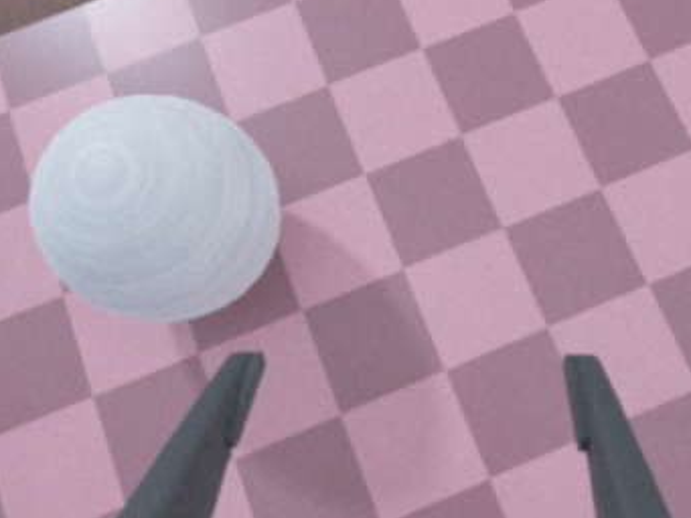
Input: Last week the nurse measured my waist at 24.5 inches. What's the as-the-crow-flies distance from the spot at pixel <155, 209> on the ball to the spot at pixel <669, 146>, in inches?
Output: The segment joining the spot at pixel <155, 209> on the ball and the spot at pixel <669, 146> has a length of 6.6 inches.
